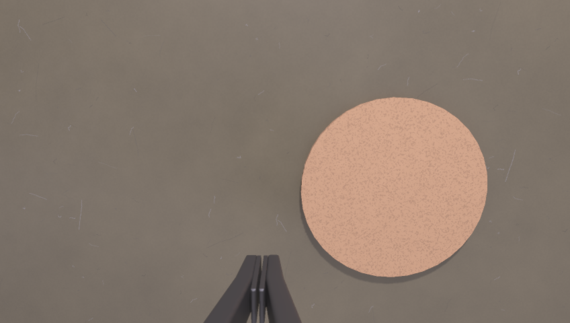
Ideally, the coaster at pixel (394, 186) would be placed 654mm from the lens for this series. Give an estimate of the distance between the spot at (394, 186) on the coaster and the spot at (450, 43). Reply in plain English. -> I get 72mm.
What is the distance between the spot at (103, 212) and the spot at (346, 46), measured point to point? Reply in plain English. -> I get 149mm.
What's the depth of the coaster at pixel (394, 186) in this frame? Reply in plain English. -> The coaster at pixel (394, 186) sits about 183mm away.
